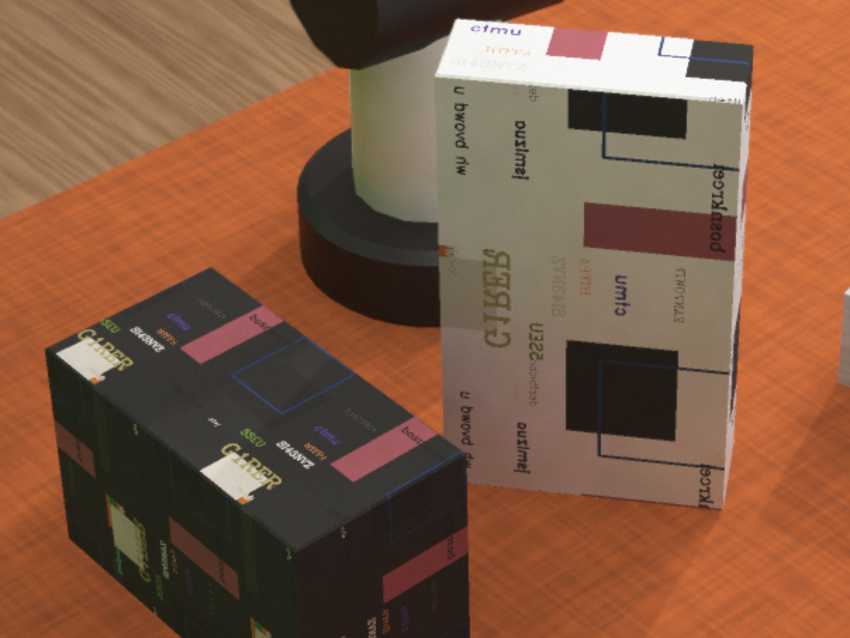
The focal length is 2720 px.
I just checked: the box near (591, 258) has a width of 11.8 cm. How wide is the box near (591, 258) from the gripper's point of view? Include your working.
Physical span ≈ 11.8 cm (as stated)
So the width is 11.8 cm.
